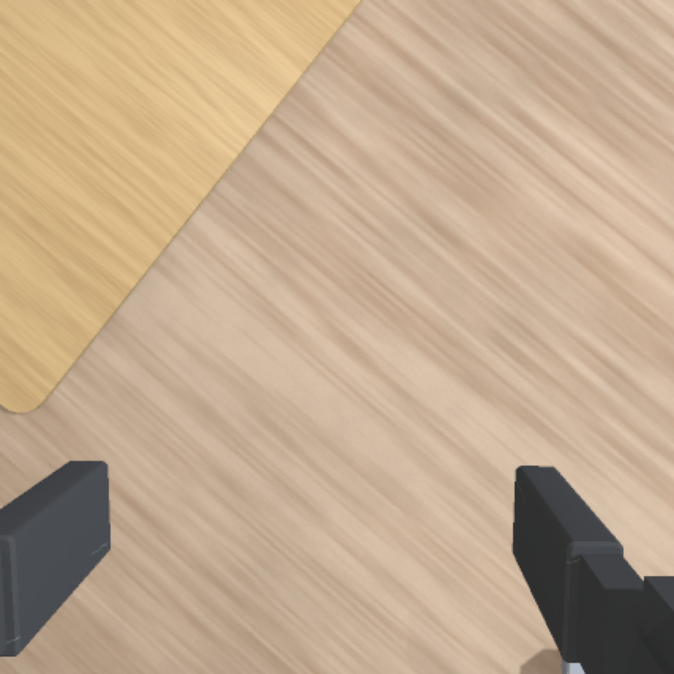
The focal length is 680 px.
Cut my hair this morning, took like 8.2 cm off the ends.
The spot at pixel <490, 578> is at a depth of 27 cm.
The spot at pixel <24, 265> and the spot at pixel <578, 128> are 23.6 cm apart.
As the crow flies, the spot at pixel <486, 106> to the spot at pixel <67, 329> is 19.7 cm.
